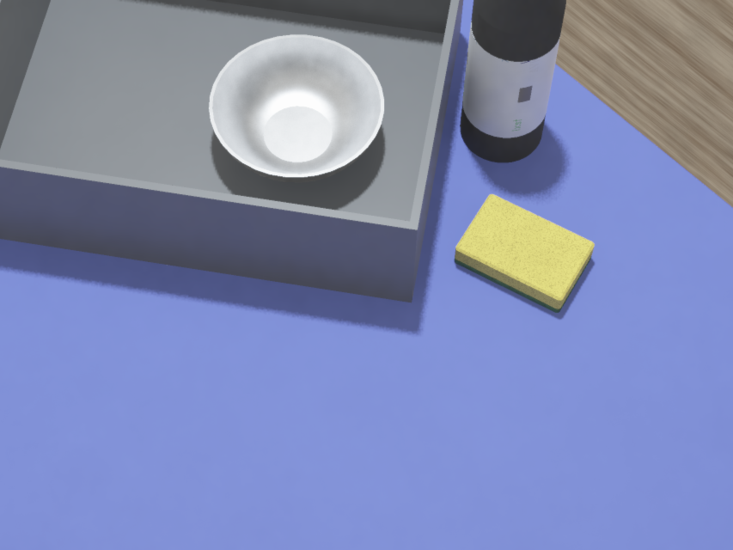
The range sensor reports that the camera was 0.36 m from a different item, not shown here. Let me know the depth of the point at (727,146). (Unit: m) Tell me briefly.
Approximately 2 m.
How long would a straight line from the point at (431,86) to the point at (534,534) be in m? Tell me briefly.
Looks like 0.4 m.
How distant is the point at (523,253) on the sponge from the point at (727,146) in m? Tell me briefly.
Roughly 0.6 m in a straight line.
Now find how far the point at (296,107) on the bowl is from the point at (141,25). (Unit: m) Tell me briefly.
The distance is about 0.2 m.
